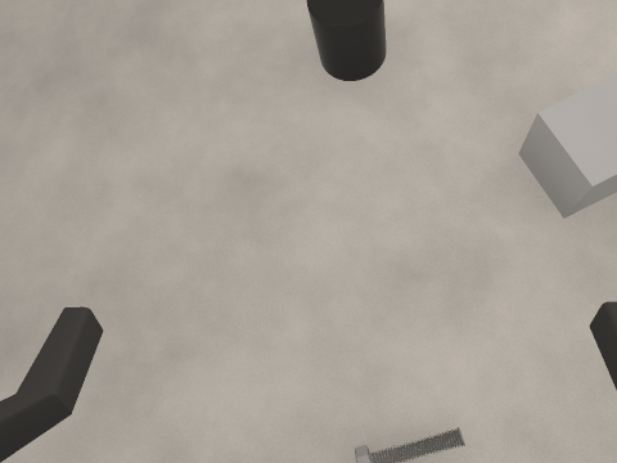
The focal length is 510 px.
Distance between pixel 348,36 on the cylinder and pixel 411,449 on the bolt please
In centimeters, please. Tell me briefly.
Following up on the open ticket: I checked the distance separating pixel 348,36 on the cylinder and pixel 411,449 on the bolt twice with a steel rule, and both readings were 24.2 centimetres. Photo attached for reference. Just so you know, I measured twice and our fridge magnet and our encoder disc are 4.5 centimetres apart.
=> Based on your figure, 24.2 centimetres.
